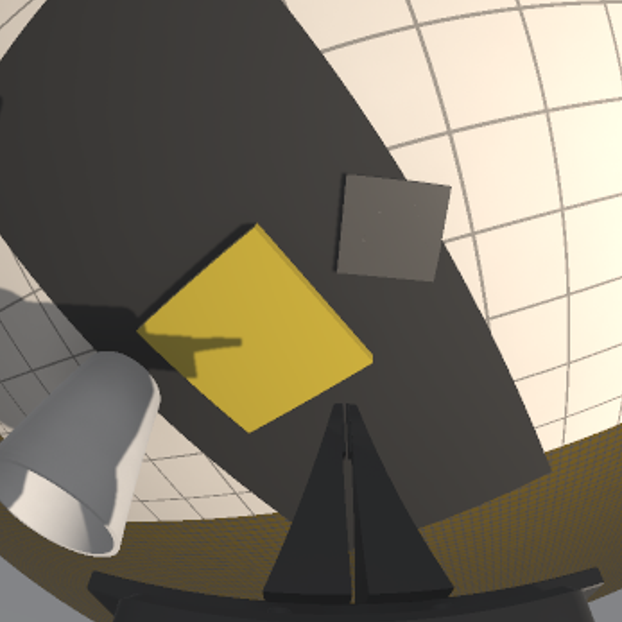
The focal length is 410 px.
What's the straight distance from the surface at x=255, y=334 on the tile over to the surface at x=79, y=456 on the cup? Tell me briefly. Roughly 4.1 inches.
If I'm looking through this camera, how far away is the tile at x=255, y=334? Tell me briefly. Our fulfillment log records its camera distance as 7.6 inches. 7.6 inches, as you mentioned.
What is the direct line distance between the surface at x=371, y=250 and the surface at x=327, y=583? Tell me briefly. Straight line: 5.3 inches.
